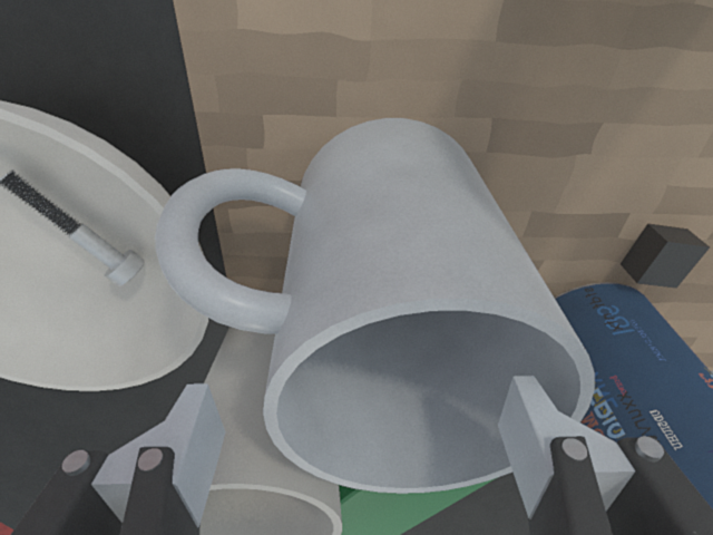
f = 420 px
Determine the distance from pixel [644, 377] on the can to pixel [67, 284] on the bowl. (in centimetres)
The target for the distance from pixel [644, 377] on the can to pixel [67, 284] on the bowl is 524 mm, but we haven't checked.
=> 24.9
